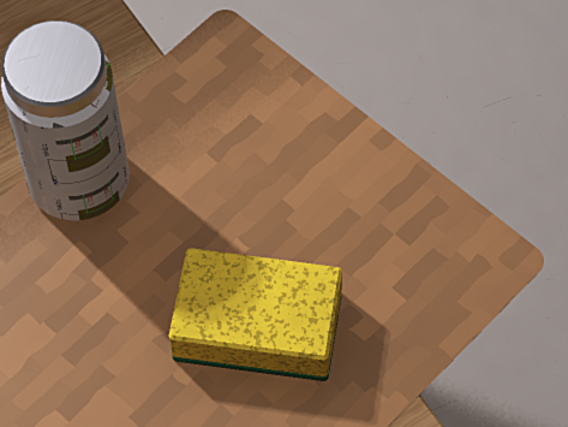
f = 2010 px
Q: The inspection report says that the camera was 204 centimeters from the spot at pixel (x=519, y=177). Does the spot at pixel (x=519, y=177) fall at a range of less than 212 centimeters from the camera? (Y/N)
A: Y
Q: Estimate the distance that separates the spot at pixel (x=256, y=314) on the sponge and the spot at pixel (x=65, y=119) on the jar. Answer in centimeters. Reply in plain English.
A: Straight line: 15 centimeters.
